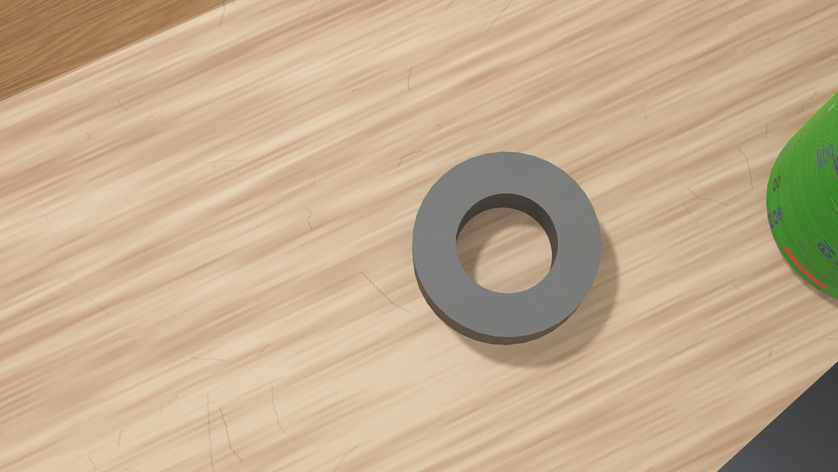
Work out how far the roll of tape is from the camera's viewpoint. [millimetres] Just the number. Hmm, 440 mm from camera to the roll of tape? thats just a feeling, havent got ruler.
391
